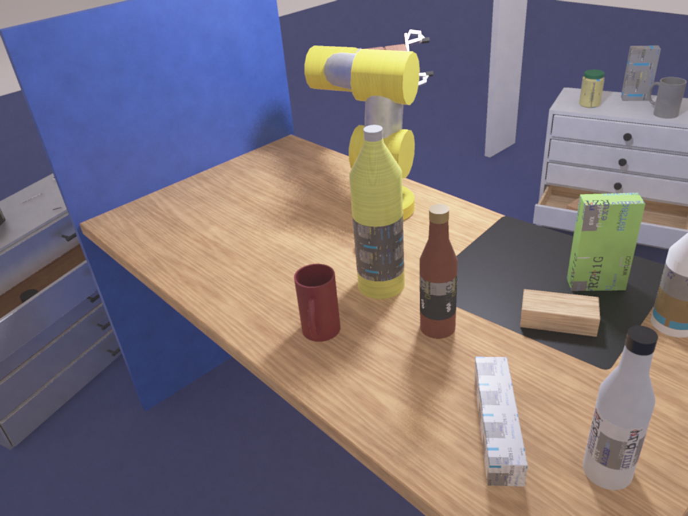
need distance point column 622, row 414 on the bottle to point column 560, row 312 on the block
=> 31.2 cm.
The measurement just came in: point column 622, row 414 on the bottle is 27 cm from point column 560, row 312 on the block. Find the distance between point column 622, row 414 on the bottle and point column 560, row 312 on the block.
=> 27 cm.
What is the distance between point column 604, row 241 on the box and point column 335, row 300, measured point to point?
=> 40 cm.
